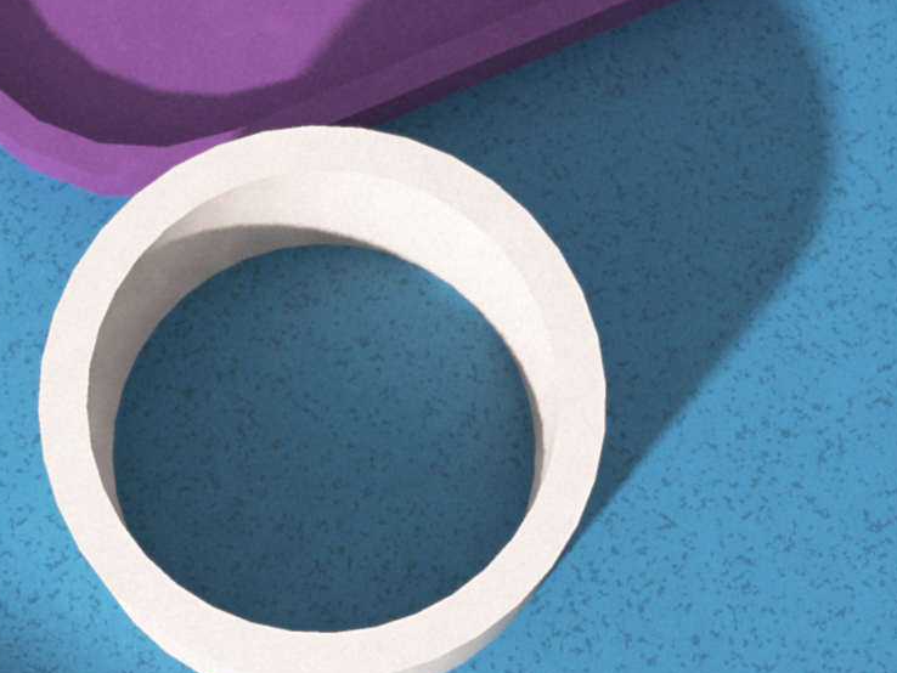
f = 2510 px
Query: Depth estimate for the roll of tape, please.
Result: 435 millimetres
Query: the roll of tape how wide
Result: 90 millimetres
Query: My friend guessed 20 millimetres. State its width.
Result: 90 millimetres
